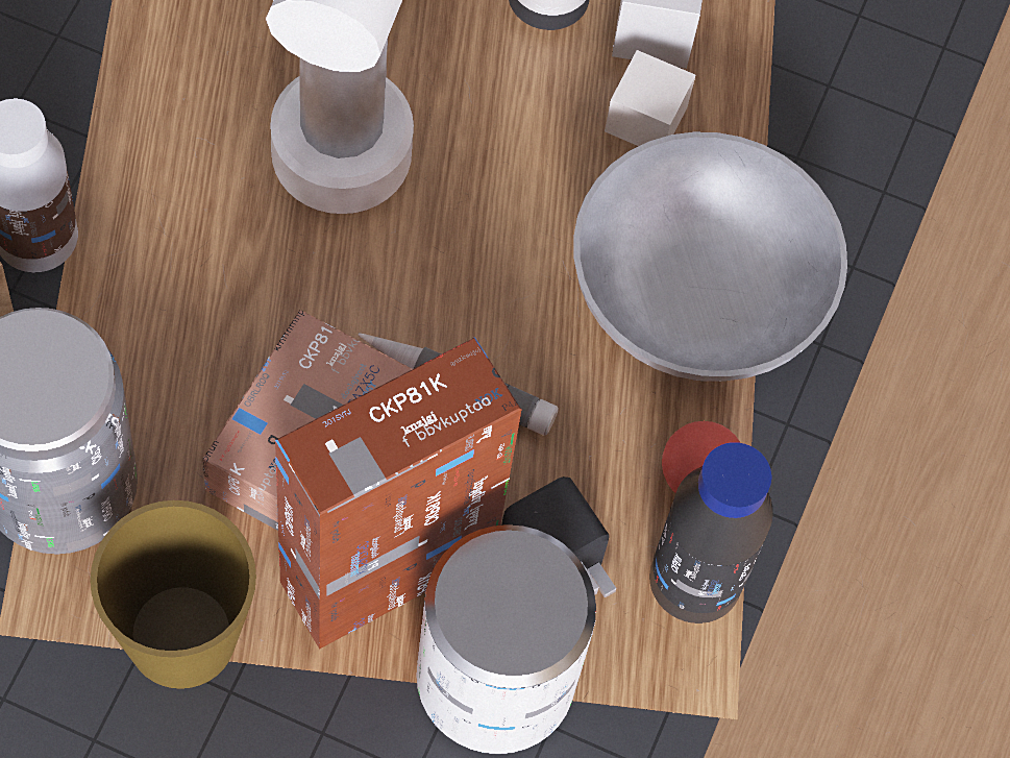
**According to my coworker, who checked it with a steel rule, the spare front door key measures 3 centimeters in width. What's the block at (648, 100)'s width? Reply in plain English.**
The span of the block at (648, 100) from edge to edge is 3.6 centimeters.

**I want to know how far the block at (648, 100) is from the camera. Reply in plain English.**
The depth of the block at (648, 100) is 131.5 centimeters.

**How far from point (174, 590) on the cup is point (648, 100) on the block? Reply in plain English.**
From point (648, 100) on the block to point (174, 590) on the cup it is 34.5 centimeters.

